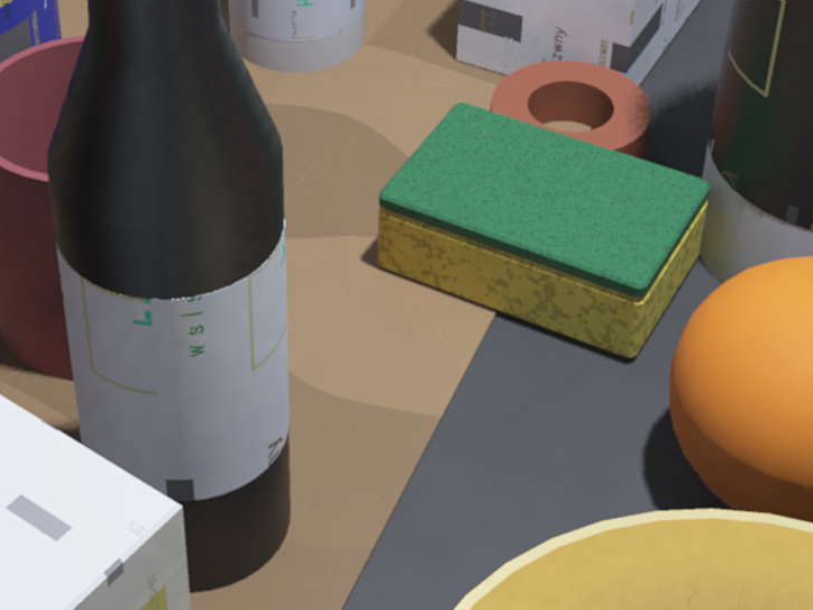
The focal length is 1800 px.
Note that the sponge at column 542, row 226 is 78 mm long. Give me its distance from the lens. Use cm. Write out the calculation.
Real size = 7.8 cm (from the question)
Edges: (399, 170), (685, 276)
Apparent size = √((685 - 399)² + (276 - 170)²) = 305 px
Depth = focal length · real size / apparent size = 1800 · 7.8 / 305 = 46.0 cm
